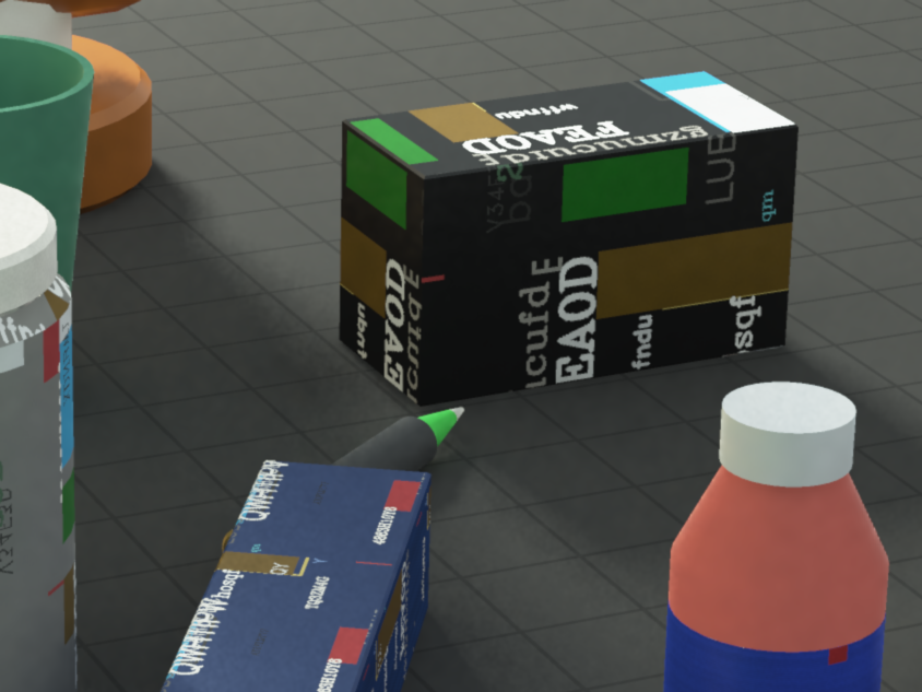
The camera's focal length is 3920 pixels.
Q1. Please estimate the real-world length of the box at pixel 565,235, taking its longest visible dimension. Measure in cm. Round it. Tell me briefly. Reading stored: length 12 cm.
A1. 12 cm.

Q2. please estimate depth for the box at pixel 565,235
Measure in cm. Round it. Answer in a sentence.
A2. That's 100 cm.

